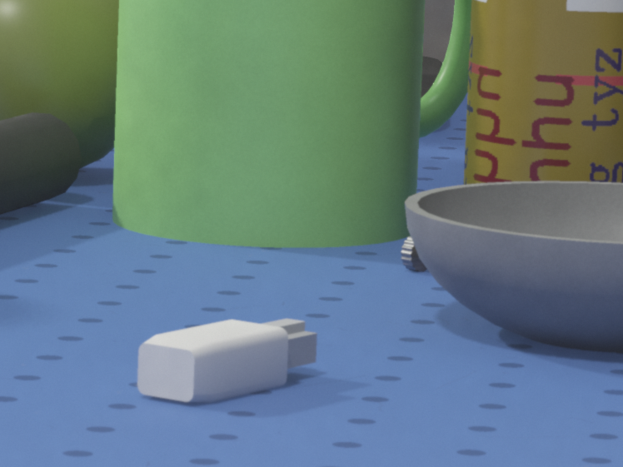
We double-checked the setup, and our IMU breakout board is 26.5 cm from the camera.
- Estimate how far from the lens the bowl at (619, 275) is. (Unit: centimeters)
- 92.2 cm
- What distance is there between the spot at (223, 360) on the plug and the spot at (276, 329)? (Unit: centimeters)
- 2.2 cm
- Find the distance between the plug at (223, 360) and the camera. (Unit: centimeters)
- 87.2 cm
